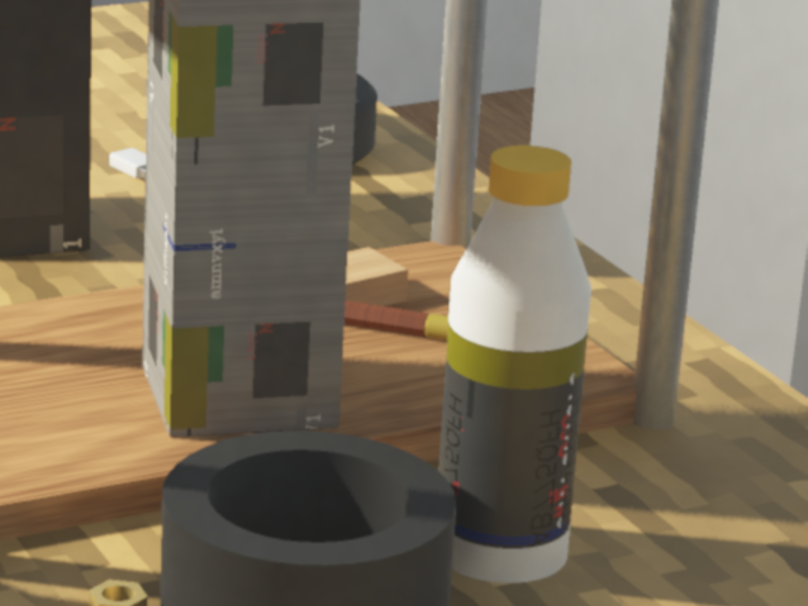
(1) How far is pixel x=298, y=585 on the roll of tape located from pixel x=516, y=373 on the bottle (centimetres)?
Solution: About 12.3 cm, straight-line.
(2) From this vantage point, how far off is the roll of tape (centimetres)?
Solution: 100.5 cm.
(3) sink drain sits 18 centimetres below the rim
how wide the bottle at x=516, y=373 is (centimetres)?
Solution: Probably around 5.1 cm.
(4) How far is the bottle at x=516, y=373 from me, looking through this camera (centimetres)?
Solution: Around 105.6 cm.
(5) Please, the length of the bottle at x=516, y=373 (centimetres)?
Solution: around 17 cm
